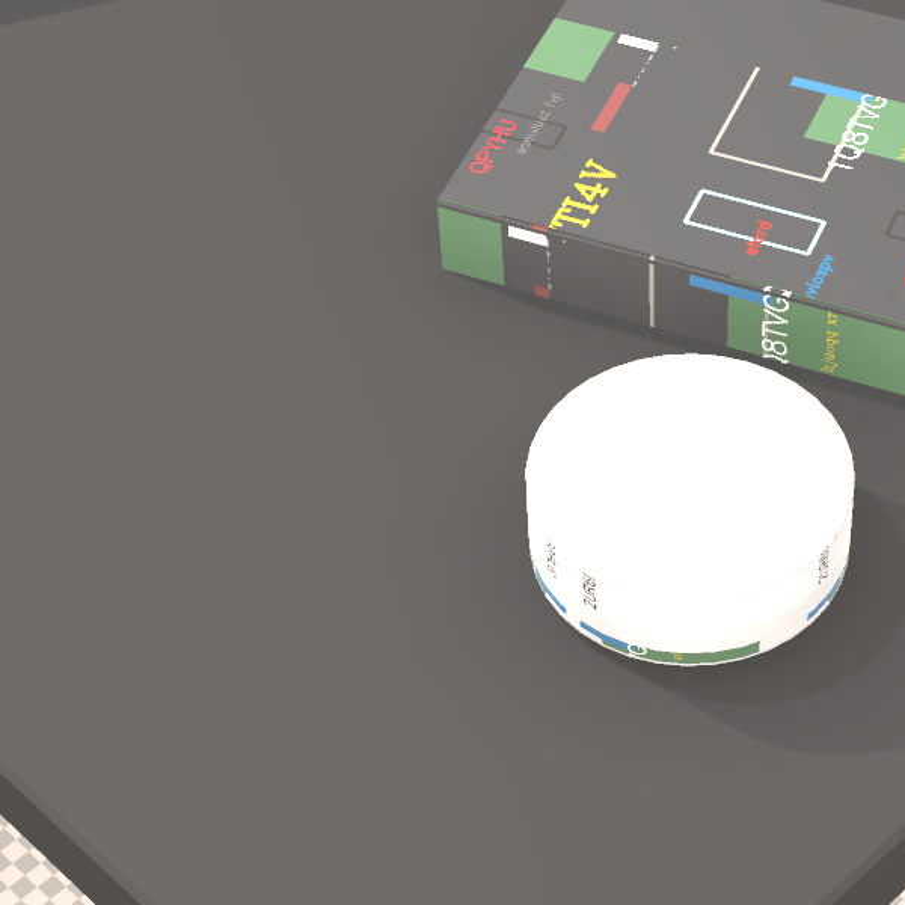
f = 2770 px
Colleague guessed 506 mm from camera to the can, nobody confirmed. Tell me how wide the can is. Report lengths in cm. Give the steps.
Distance from the camera ≈ 70.6 cm
Edge pixels: (528, 510), (851, 510)
Apparent size = 851 − 528 = 323 px
True size = distance from the camera × apparent size ÷ focal length = 70.6 × 323 ÷ 2770 = 8.2 cm
